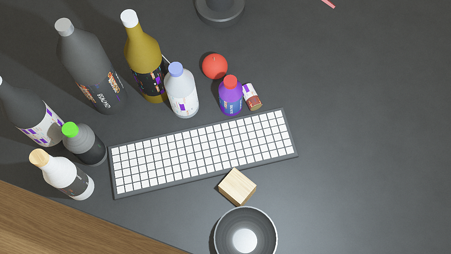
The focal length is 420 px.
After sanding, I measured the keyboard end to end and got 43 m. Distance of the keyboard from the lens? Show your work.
43 m can't be right, so I'll go by the picture.
Physical span ≈ 43.3 cm
Edges: (111, 173), (290, 131)
Span in the image = √((290 - 111)² + (173 - 131)²) = 184 px
Distance from the camera = focal length · physical span / span in the image = 420 · 43.3 / 184 = 98.8 cm
